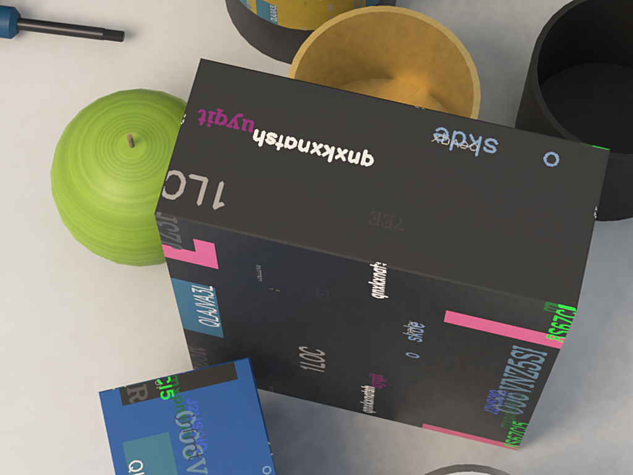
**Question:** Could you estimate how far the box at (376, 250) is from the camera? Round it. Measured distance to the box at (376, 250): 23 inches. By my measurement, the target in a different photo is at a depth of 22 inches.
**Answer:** 23 inches

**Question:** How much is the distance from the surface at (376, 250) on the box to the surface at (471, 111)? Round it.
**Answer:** 7 inches

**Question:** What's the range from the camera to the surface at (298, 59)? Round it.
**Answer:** 29 inches

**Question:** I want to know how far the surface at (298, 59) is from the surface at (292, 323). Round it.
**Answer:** 5 inches

